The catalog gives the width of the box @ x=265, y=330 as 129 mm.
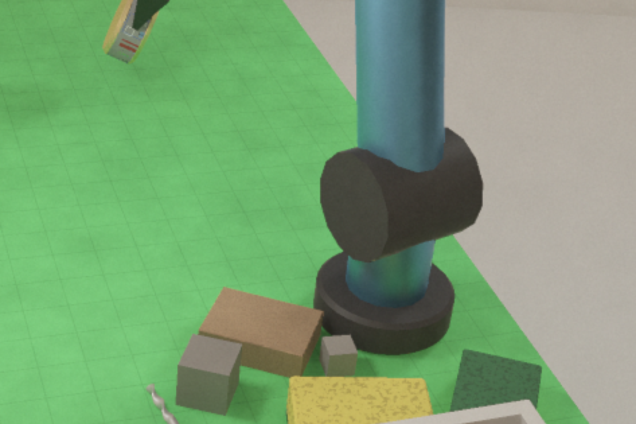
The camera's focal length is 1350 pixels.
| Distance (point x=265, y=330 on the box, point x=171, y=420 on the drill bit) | 167 mm. |
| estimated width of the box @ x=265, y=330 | 129 mm. |
